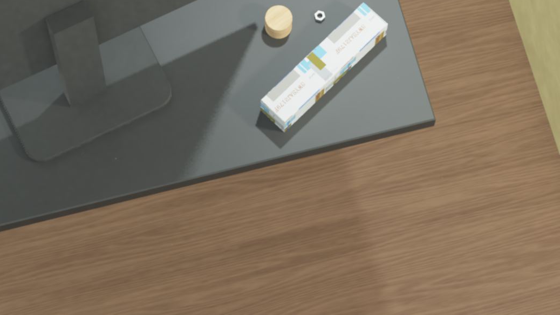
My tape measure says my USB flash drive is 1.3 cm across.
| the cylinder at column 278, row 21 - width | 4 cm. |
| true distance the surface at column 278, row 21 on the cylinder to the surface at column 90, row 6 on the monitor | 33 cm. |
